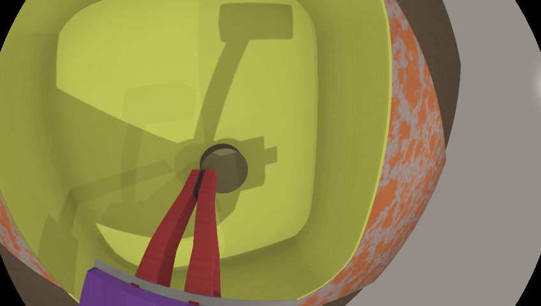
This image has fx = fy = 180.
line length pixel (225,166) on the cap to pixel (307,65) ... 127 mm.
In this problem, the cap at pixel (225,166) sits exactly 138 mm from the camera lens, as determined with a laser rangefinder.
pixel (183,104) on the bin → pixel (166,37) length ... 57 mm.
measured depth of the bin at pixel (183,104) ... 124 mm.
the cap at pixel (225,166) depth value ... 138 mm.
